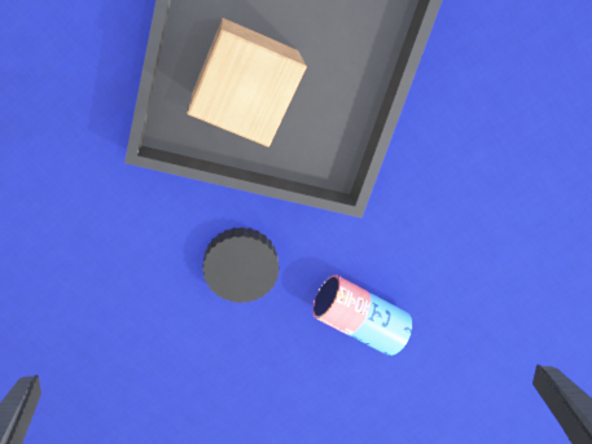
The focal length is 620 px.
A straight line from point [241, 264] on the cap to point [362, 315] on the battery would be 9 cm long.
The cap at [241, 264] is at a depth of 42 cm.
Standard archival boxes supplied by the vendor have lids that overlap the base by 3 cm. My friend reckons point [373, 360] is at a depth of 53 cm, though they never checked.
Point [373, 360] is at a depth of 48 cm.
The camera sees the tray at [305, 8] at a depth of 36 cm.
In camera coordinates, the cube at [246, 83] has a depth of 33 cm.
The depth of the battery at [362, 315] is 43 cm.
